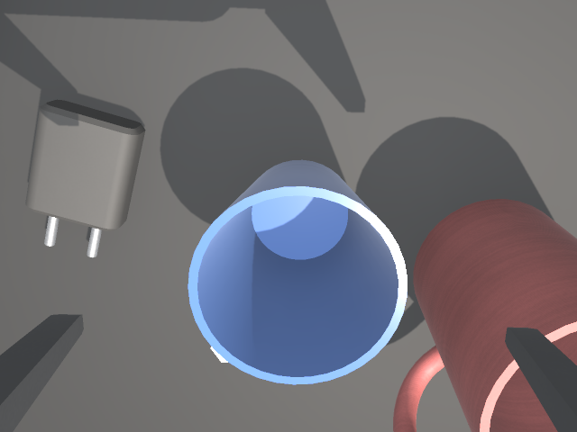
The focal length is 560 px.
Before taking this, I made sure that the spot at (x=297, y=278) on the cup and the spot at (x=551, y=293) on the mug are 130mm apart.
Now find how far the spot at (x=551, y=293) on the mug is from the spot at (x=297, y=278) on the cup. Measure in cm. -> 13 cm
